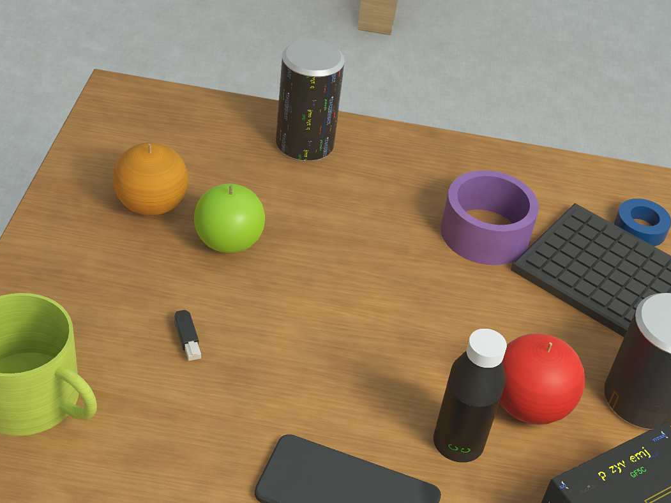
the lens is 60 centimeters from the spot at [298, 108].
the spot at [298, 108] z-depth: 60 centimeters
